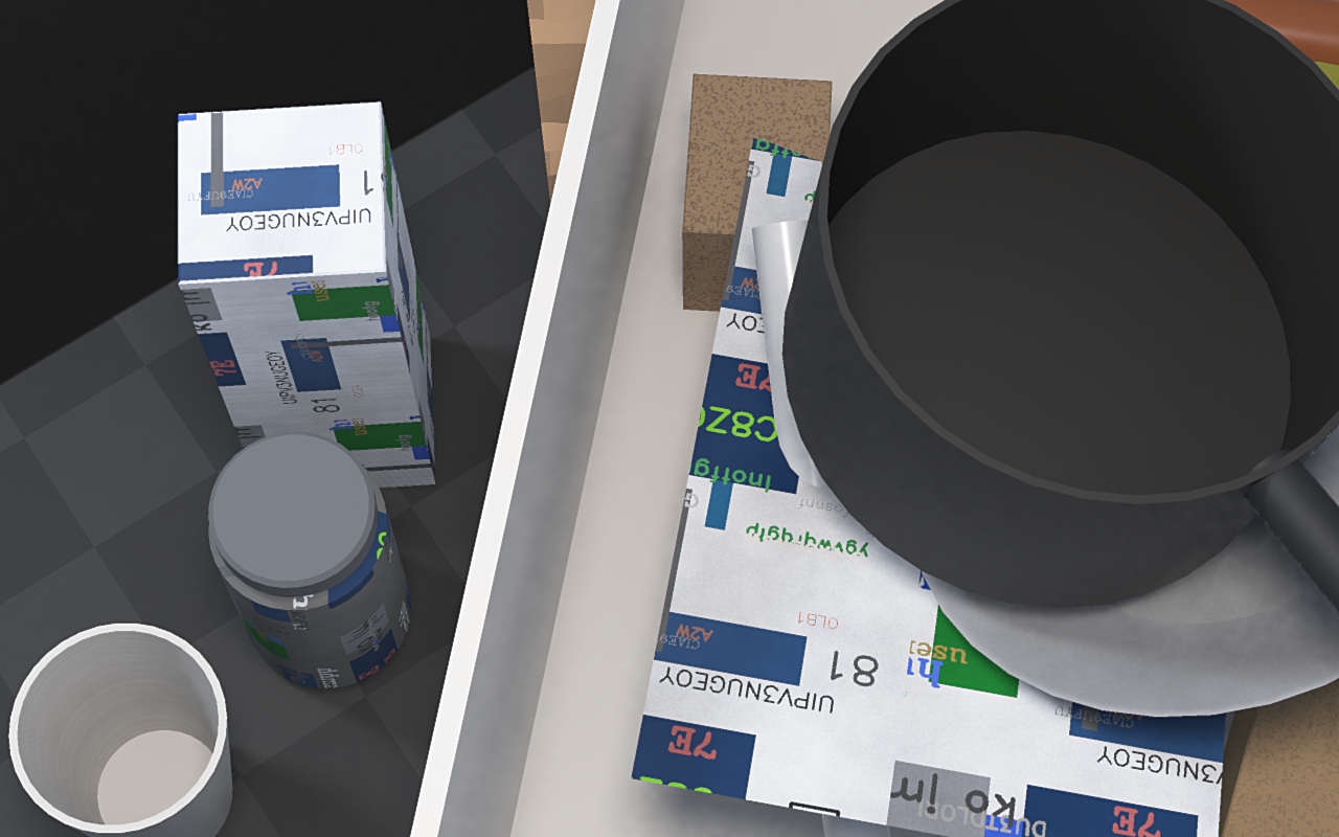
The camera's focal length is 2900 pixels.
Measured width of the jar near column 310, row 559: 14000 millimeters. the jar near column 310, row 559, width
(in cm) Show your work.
14000 millimeters can't be right, so I'll go by the picture.
Depth ~ 110.1 cm
Edge pixels: (227, 587), (392, 532)
Size in the image = sqrt((392 - 227)**2 + (587 - 532)**2) = 174 px
True size = depth * size in the image / focal length = 110.1 * 174 / 2900 = 6.6 cm
